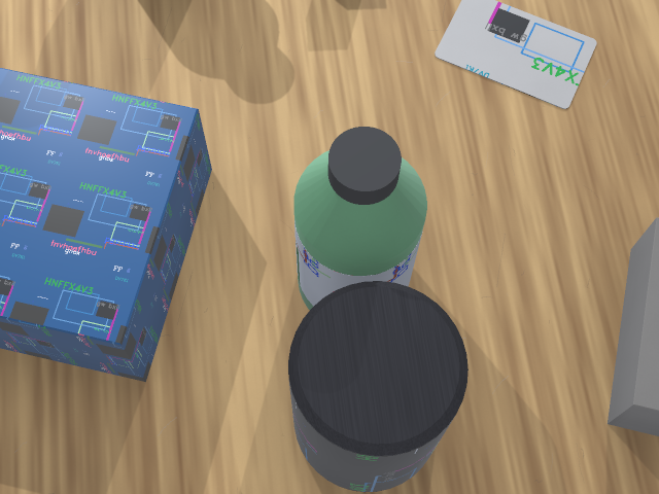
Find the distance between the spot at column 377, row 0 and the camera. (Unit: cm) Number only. 58.9
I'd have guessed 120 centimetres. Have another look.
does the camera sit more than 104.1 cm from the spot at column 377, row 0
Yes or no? No.
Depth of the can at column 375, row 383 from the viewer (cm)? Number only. 38.4
